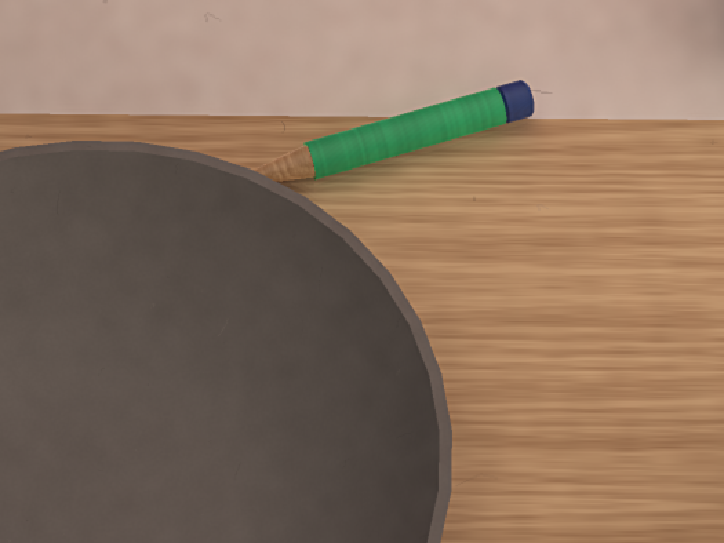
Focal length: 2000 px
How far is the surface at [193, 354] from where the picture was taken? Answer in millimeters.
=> around 521 millimeters
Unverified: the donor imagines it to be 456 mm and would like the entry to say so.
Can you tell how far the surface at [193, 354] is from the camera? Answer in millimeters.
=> around 521 millimeters
